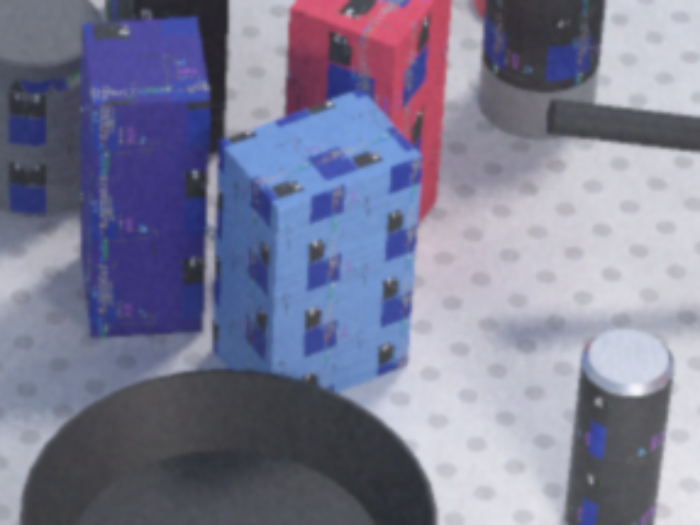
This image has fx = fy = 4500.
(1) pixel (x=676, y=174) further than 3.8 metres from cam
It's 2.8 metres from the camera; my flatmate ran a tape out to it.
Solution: No
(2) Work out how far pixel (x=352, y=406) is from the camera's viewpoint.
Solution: 2.6 metres
